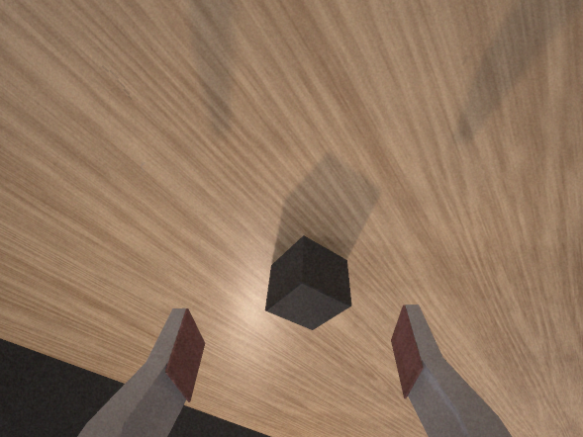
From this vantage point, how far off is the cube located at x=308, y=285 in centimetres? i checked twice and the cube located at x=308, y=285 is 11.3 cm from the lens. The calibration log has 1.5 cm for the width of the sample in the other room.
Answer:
11.3 cm.
